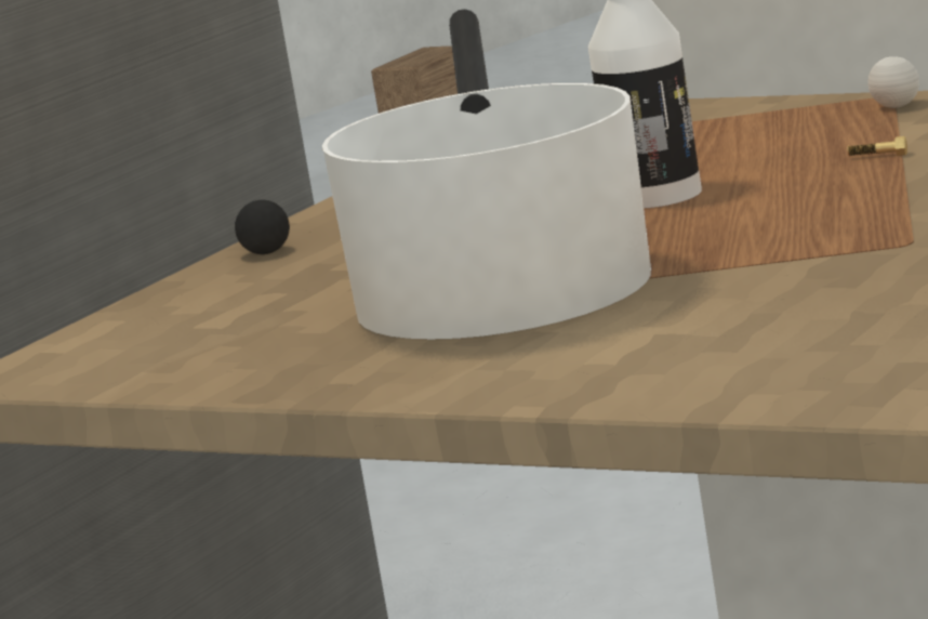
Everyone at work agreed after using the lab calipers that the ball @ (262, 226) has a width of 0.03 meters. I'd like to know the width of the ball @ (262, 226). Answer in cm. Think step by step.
Physical size = 3.0 cm (from the question)
Answer: 3.0 cm
